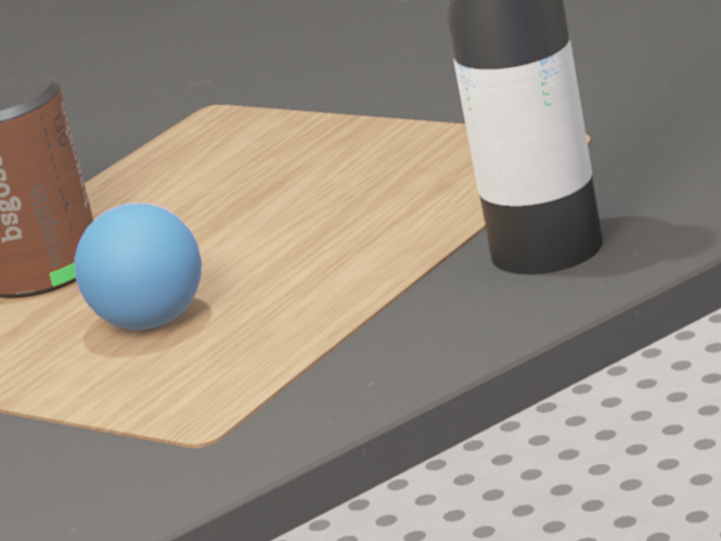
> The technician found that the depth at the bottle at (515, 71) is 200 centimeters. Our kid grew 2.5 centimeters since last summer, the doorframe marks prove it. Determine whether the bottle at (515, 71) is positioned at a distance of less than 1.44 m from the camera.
No
